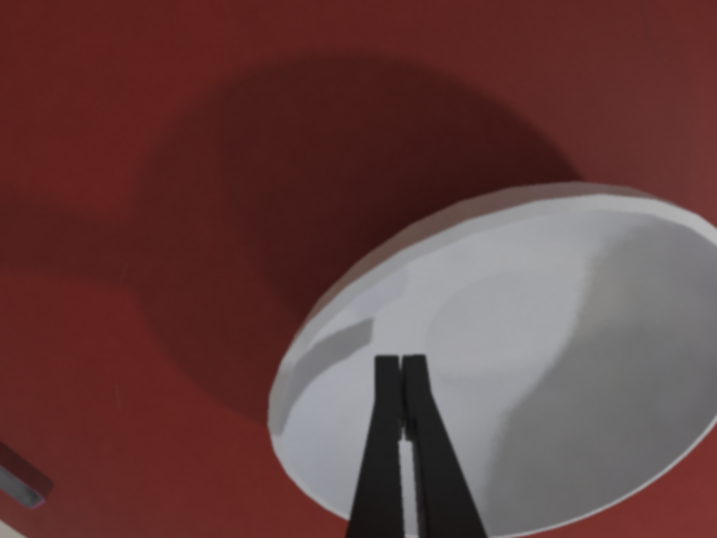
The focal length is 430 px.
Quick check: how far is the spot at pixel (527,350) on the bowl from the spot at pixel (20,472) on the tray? 39 centimetres.
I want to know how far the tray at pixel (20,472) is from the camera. 25 centimetres.
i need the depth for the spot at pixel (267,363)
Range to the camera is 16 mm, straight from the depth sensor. It looks closer to 16 centimetres, so I'd double-check that 16 mm.
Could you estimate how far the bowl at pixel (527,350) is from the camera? 15 centimetres.
